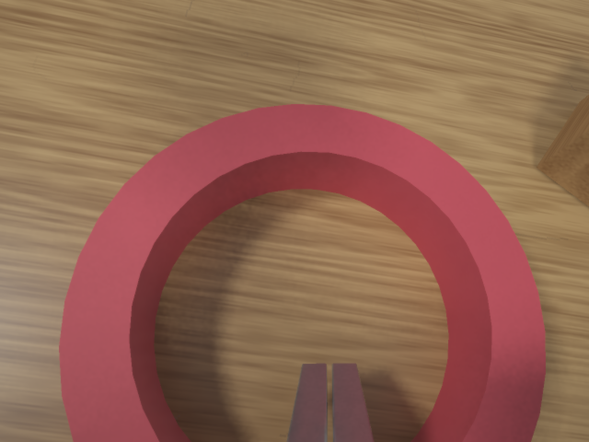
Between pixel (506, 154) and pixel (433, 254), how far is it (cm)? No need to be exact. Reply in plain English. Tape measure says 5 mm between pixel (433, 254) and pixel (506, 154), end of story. I think there's been a mix-up: it looks like 5 cm, not 5 mm.
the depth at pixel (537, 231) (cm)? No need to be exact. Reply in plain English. The depth is 13 cm.
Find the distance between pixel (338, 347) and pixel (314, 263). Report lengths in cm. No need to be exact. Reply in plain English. The distance is about 2 cm.
